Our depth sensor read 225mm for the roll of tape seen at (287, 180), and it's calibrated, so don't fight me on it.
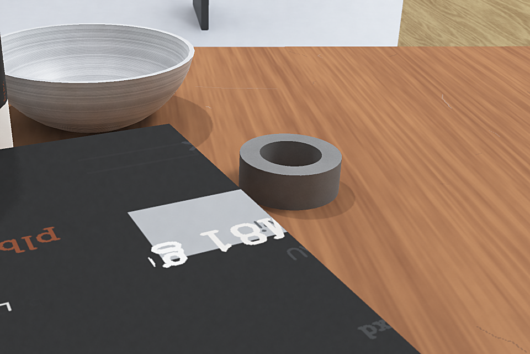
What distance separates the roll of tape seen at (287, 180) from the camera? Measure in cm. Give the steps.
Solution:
Distance from the camera ≈ 22.5 cm, as given
No estimate is needed, so the answer is 22.5 cm.
